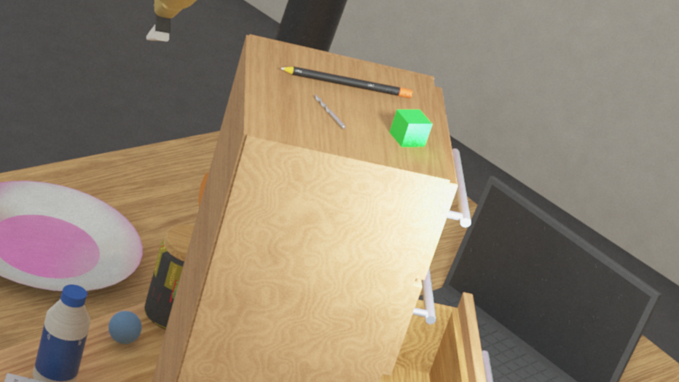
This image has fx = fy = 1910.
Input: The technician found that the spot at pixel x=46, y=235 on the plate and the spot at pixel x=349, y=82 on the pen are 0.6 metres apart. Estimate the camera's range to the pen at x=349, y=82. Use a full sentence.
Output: Relative to the camera, the pen at x=349, y=82 sits at a depth of 1.75 metres.
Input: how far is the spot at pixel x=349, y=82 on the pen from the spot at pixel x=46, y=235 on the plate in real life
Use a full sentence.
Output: In the real scene, the spot at pixel x=46, y=235 on the plate and the spot at pixel x=349, y=82 on the pen are separated by 0.6 metres, point to point.
